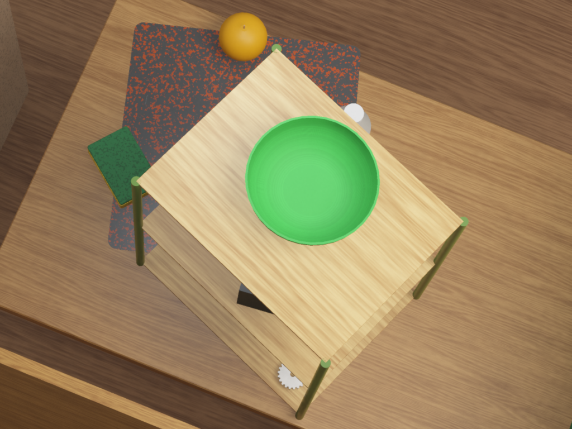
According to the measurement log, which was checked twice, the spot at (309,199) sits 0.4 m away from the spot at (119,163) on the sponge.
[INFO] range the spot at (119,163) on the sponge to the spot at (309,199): 0.4 m
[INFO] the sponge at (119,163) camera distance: 2 m
